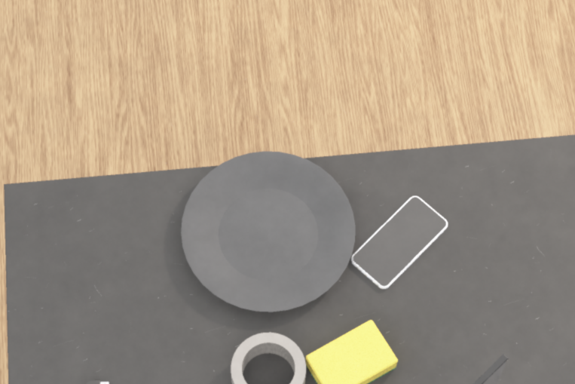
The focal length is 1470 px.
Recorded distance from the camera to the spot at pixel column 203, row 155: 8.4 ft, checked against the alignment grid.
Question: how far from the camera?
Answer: The depth is 8.4 ft.

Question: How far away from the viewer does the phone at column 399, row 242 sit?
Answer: 5.9 ft from the camera.

